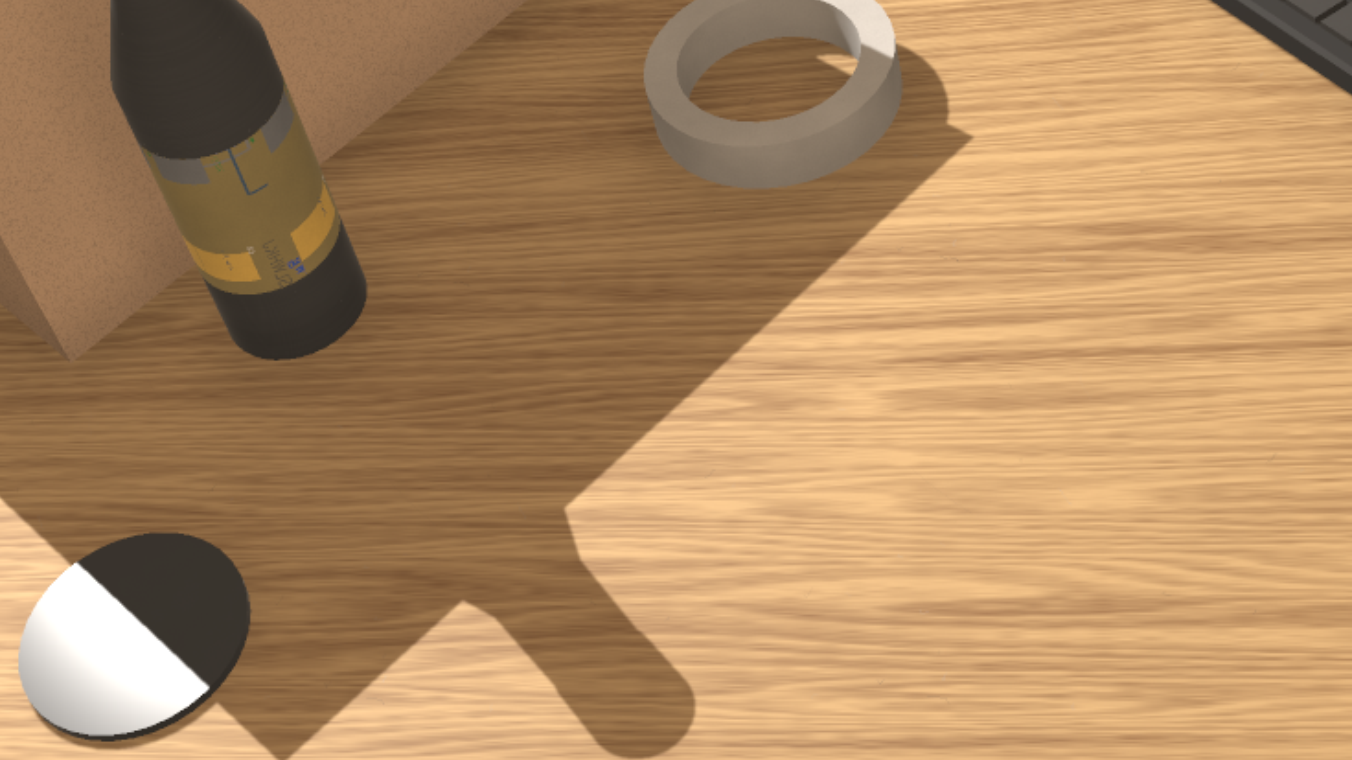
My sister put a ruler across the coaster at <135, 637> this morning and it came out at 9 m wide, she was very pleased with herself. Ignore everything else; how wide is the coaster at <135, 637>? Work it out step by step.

9 m can't be right, so I'll go by the picture.
Depth ≈ 87.6 cm
Edges: (34, 704), (236, 569)
Size in the image = sqrt((236 - 34)^2 + (704 - 569)^2) = 243 px
Focal length ≈ 2400 px
Real size = depth * size in the image / focal length = 87.6 * 243 / 2400 = 8.9 cm
